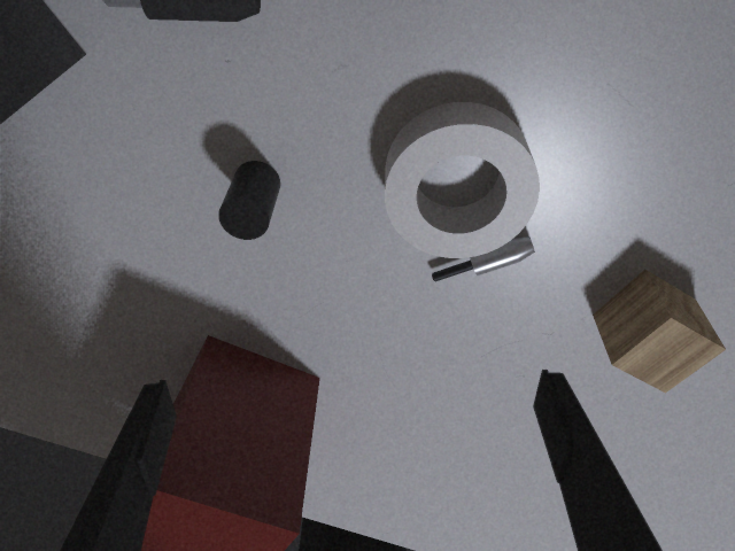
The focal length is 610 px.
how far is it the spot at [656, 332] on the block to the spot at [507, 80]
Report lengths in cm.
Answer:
11.3 centimetres
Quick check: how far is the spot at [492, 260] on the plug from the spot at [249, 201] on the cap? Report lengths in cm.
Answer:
9.9 centimetres
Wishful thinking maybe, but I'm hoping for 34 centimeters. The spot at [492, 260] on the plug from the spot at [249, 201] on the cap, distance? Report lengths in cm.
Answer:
9.9 centimetres
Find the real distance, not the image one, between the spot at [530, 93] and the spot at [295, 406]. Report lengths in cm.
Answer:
17 centimetres
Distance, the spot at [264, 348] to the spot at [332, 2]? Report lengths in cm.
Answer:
16.2 centimetres
